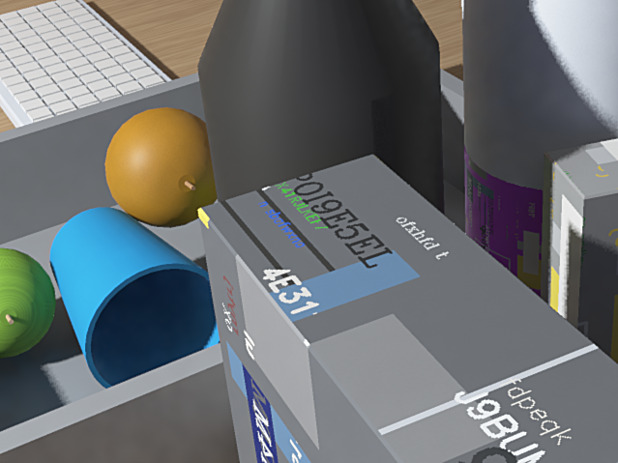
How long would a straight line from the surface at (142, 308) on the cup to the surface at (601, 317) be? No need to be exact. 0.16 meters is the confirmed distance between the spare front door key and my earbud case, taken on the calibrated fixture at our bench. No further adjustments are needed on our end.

0.31 meters

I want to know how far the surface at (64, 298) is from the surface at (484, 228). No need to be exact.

0.25 meters

